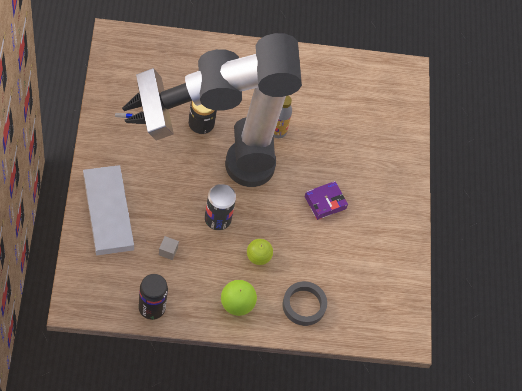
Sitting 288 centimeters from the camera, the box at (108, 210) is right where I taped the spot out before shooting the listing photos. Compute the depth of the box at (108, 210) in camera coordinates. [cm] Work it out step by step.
Depth = 288.0 cm (your figure)
So the depth is 288.0 cm.
